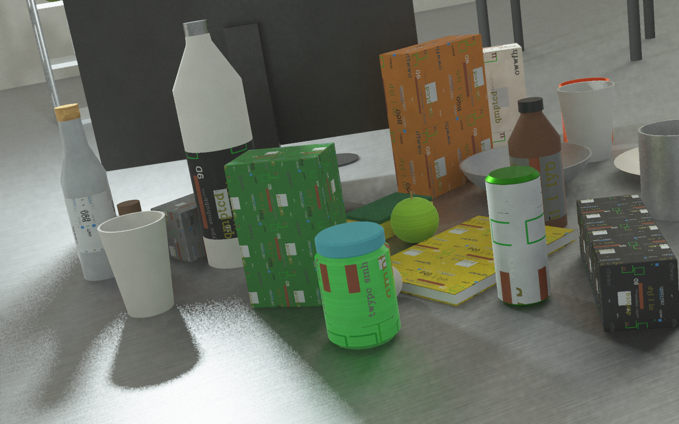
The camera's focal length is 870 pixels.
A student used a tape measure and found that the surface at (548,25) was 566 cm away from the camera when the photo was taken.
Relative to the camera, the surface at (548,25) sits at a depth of 566 cm.
